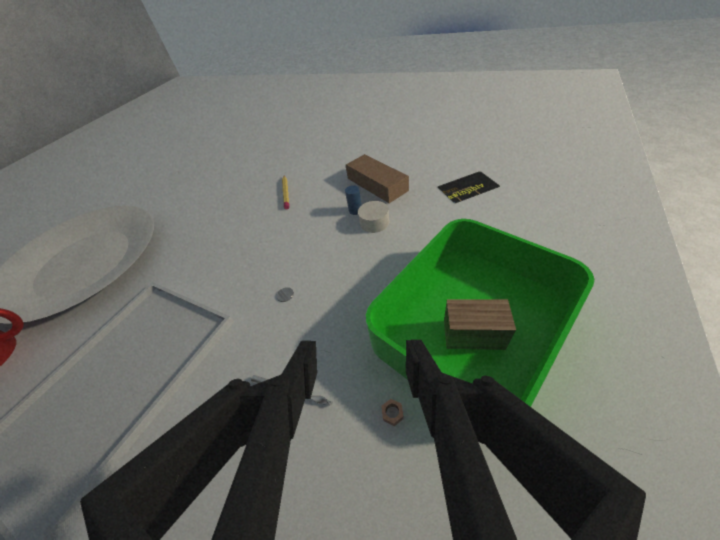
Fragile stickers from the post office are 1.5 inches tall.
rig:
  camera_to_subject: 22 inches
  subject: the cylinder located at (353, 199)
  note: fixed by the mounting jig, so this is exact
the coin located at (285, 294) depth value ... 18.8 inches
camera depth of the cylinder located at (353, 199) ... 22 inches
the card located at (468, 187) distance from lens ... 23.4 inches
